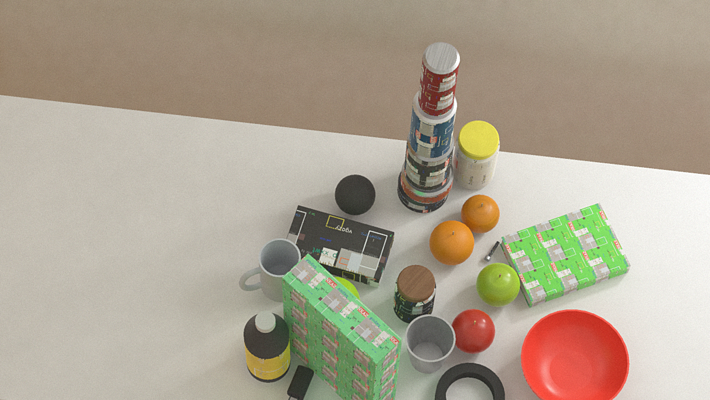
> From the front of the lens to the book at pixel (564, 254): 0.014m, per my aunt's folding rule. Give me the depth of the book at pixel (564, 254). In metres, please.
About 2.77m, going by the photo. Is 0.014m a typo?
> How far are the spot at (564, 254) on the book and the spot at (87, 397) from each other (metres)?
0.79m
